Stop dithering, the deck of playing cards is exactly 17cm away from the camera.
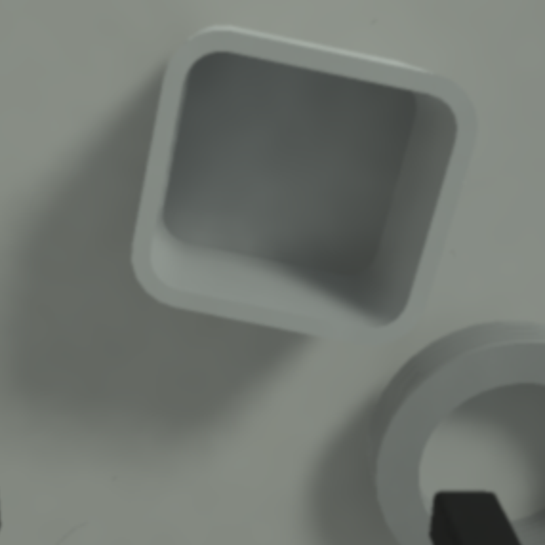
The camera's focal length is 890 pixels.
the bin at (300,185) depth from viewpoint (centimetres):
34
